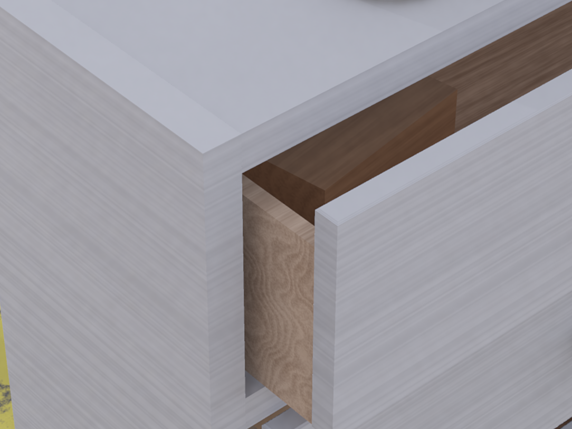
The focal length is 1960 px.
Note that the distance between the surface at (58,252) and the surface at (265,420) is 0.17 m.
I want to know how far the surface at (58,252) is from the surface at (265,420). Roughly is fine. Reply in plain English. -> Measured point to point, the surface at (58,252) and the surface at (265,420) are 0.17 m apart.
